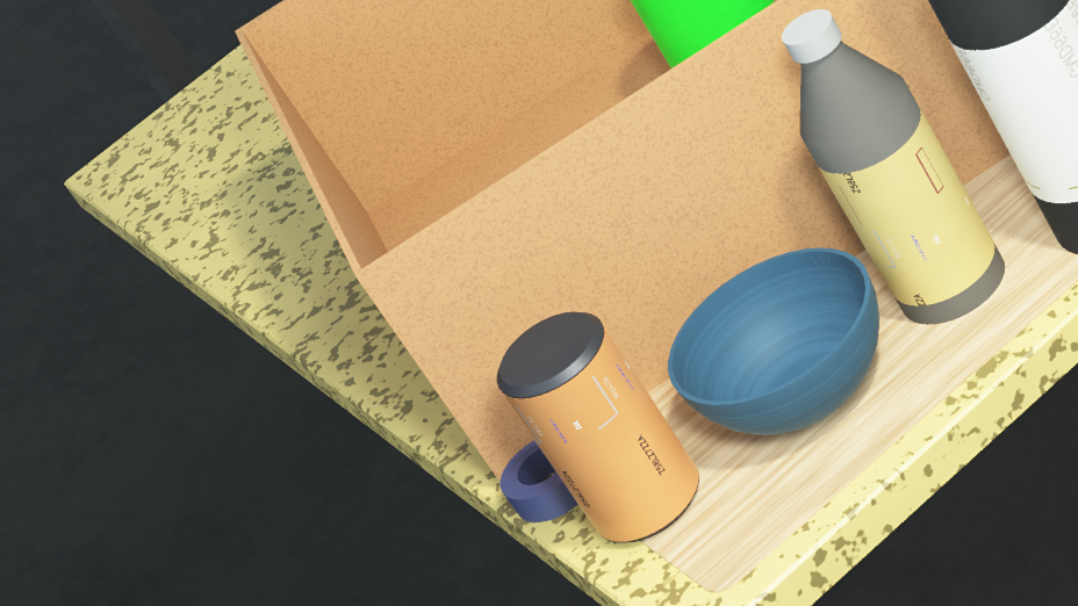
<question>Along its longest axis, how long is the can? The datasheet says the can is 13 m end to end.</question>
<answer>13 m can't be right. It looks like about 13 cm.</answer>
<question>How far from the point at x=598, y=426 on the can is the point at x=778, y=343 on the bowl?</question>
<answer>15 cm</answer>
